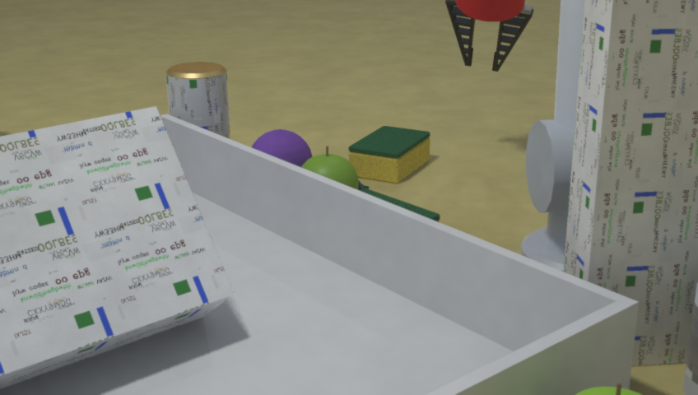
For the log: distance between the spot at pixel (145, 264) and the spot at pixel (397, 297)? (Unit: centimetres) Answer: about 21.6 cm
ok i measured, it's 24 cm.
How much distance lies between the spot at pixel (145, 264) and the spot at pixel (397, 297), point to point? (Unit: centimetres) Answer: 24 cm
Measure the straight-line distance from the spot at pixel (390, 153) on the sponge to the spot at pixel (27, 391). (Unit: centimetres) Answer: about 56 cm
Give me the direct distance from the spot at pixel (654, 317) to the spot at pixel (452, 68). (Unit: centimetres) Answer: about 106.2 cm
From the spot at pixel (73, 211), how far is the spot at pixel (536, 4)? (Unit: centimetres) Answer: about 189.1 cm
